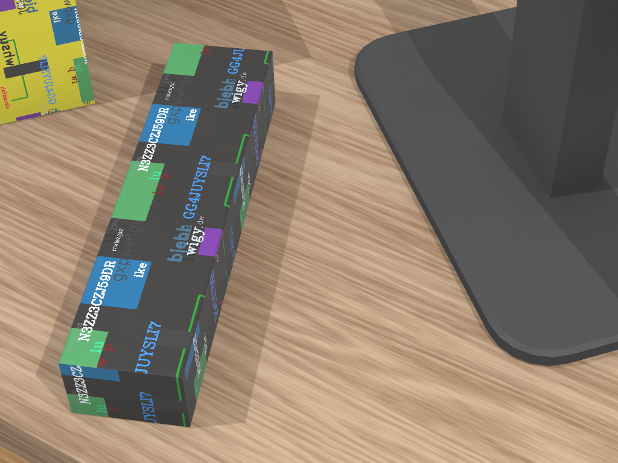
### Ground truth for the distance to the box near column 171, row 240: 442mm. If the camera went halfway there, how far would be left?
That would be 221mm.

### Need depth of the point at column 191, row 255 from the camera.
The camera is 437mm from the point at column 191, row 255.

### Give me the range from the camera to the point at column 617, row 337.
Depth: 436mm.

